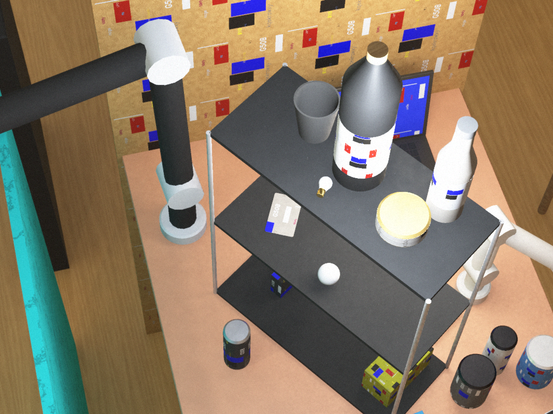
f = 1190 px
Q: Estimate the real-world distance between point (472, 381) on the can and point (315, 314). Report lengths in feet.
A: 1.2 ft
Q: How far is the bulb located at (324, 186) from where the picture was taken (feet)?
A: 6.2 ft
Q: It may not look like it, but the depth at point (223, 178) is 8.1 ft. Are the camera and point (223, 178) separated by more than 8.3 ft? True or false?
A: false
